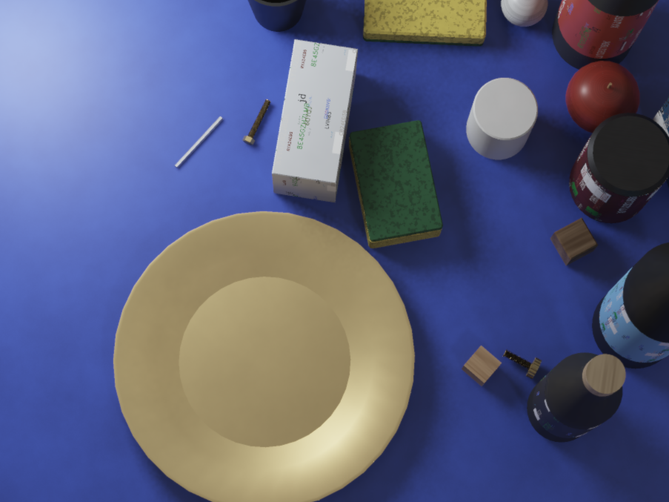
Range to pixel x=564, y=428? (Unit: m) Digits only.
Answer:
1.36
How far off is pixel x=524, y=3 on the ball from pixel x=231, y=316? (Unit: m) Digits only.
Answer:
0.39
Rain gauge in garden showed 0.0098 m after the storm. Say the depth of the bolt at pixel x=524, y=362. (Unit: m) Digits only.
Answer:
1.46
